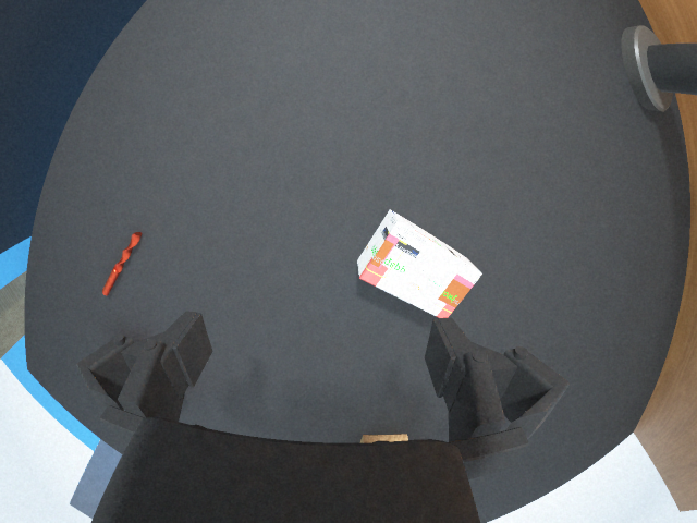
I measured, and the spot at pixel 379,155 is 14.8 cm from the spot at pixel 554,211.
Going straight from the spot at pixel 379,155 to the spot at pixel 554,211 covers 14.8 cm.
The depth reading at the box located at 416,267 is 16 cm.
